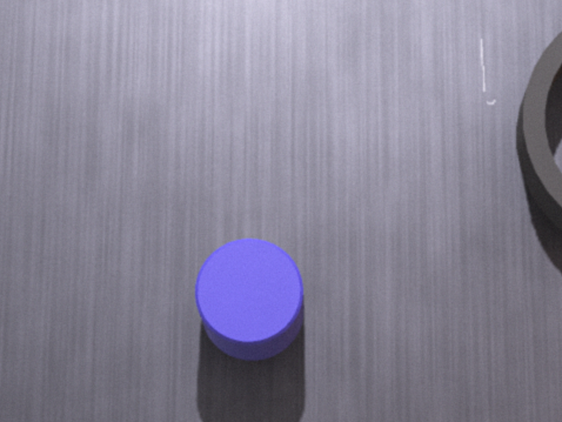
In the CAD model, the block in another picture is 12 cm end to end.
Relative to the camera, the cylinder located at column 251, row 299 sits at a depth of 61.1 cm.
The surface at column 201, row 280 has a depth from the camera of 61.3 cm.
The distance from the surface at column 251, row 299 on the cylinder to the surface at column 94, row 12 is 13.6 cm.
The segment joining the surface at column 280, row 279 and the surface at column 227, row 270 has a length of 1.8 cm.
